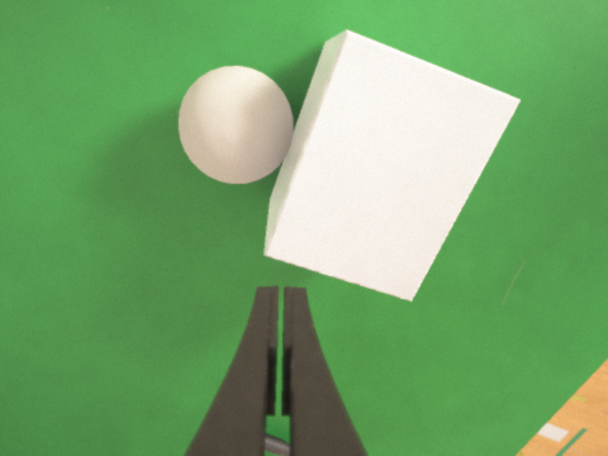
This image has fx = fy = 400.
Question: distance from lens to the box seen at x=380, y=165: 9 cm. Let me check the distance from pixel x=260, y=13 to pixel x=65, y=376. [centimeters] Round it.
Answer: approximately 16 cm

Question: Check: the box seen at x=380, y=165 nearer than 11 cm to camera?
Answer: yes

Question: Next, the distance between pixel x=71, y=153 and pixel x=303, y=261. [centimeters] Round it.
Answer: approximately 9 cm

